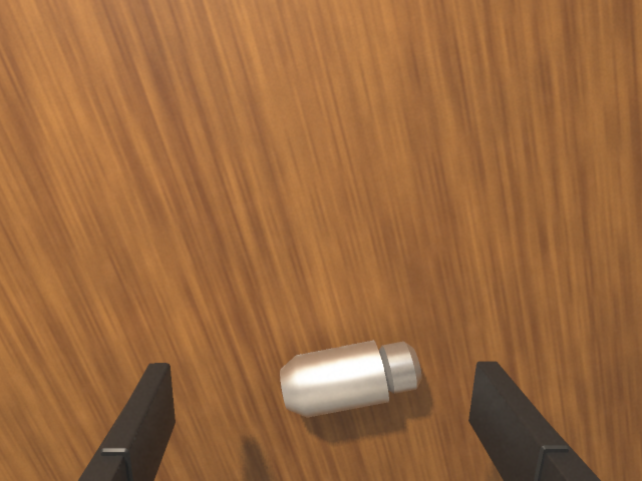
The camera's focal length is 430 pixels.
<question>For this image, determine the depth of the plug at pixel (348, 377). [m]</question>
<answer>0.156 m</answer>
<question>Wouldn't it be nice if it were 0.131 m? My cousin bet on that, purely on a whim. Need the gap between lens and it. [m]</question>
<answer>0.156 m</answer>
